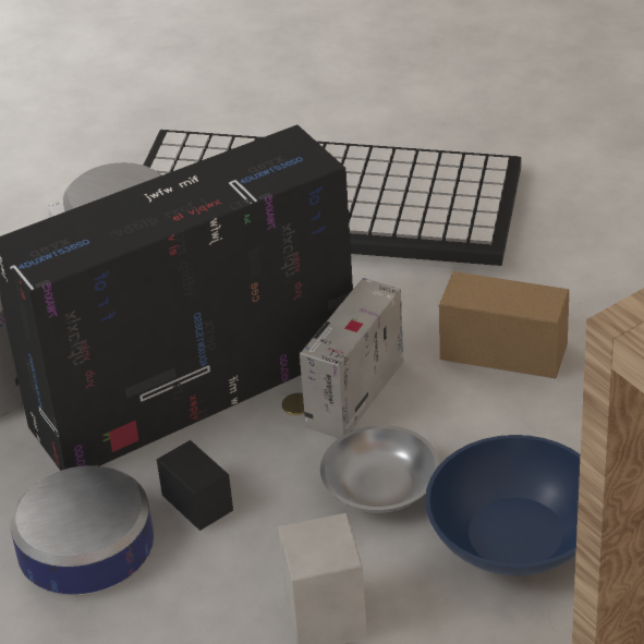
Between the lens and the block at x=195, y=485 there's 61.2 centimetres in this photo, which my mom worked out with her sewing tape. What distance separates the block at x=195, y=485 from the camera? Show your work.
Distance ≈ 61.2 cm (given)
So the depth is 61.2 cm.
